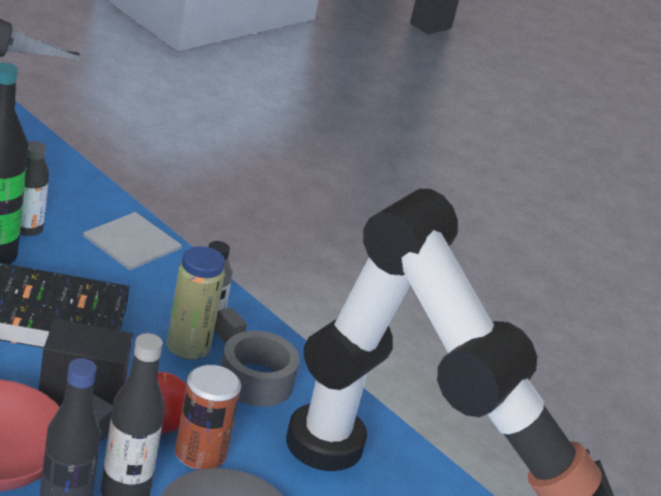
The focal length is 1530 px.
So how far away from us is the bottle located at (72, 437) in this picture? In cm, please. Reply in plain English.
The depth is 169 cm.

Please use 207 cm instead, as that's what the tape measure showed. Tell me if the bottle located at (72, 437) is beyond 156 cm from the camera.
yes

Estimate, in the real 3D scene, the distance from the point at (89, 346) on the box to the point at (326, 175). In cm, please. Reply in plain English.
261 cm

